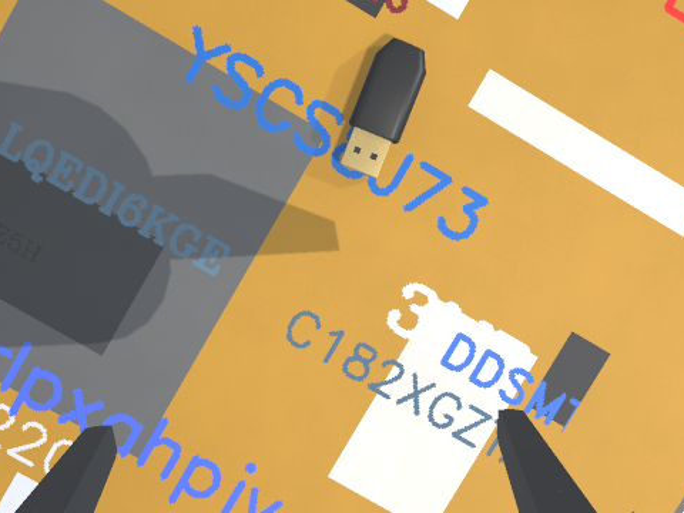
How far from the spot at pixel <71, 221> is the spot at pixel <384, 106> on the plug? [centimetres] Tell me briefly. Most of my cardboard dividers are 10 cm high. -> Somewhere around 10.2 cm.
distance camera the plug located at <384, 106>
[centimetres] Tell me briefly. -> Roughly 20.3 cm from the viewpoint.
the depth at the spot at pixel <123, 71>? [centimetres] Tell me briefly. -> 21 cm or so.
